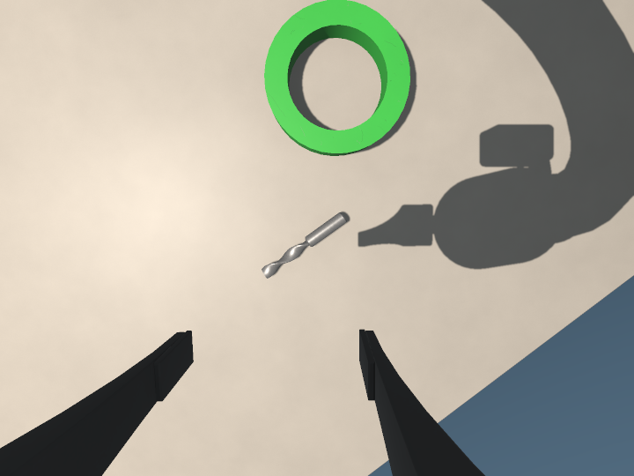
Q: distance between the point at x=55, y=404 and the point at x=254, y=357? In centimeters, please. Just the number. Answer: 18.8
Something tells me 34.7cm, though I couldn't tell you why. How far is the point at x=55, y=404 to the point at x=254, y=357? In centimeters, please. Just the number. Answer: 18.8
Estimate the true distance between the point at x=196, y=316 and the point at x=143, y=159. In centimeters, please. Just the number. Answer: 14.3
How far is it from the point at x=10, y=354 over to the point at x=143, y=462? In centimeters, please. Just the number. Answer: 15.6
